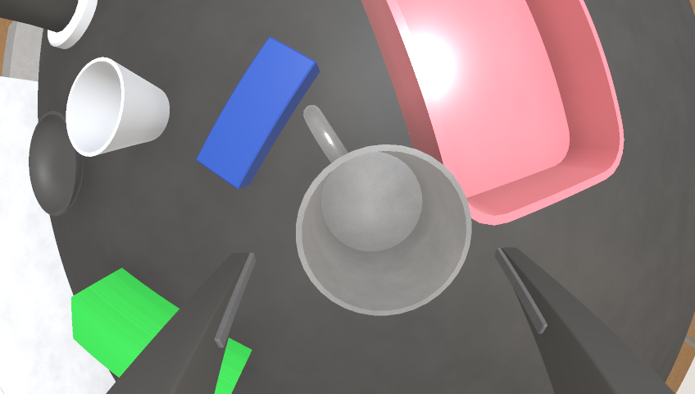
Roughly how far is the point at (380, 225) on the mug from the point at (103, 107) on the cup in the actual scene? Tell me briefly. Somewhere around 11 inches.
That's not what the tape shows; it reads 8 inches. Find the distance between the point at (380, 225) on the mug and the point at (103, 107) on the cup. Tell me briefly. Using the given value, 8 inches.
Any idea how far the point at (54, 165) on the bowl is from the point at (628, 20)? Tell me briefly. 22 inches
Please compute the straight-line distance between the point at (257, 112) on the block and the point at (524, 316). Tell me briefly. 9 inches
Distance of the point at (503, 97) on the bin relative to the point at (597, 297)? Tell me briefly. It comes to 8 inches.
